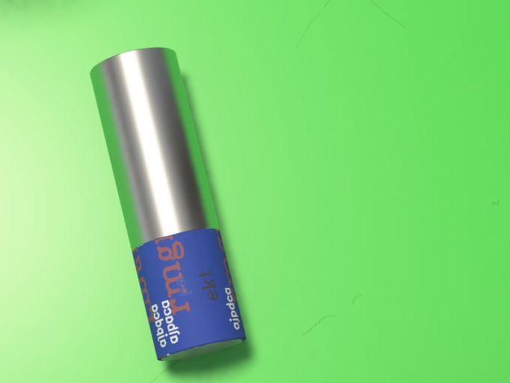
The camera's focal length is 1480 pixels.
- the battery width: 2 cm
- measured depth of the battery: 33.5 cm
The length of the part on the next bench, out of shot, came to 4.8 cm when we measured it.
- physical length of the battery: 7.1 cm
